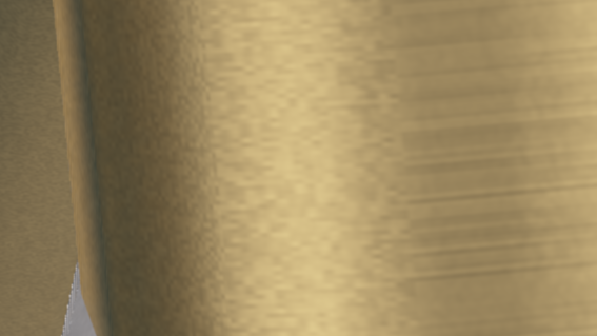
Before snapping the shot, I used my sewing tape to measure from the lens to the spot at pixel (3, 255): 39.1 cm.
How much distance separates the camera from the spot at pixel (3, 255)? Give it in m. Measured from the camera, the spot at pixel (3, 255) is 0.391 m away.
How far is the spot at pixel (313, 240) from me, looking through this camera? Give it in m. The spot at pixel (313, 240) has a depth from the camera of 0.241 m.
